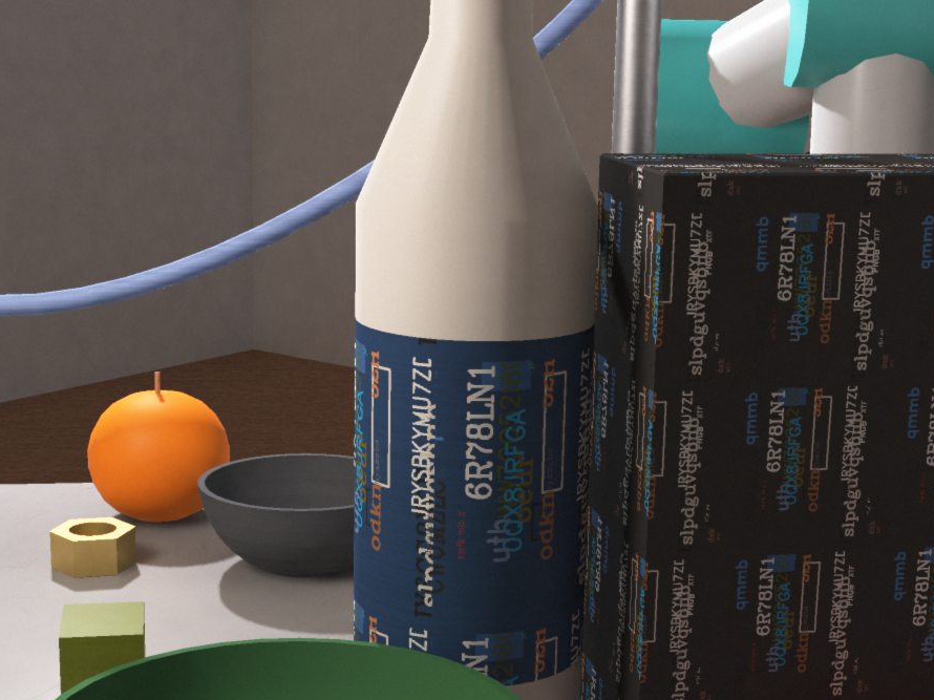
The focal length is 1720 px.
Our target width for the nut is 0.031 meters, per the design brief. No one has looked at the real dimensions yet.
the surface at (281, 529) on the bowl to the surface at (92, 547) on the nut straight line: 0.088 meters.
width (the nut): 0.037 meters.
